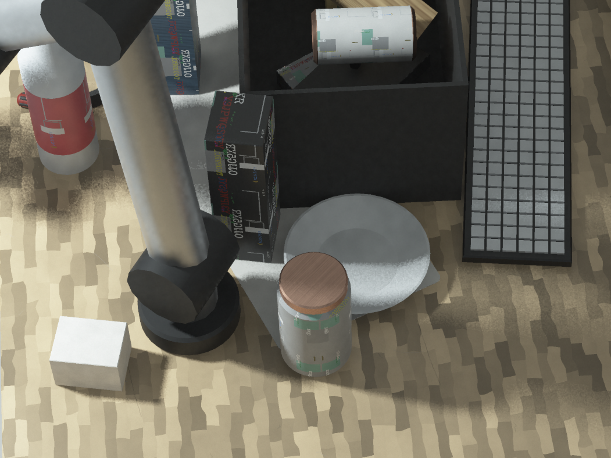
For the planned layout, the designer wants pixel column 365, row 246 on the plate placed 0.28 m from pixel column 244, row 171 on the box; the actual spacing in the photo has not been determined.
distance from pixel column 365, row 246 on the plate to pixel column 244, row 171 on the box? Roughly 0.22 m
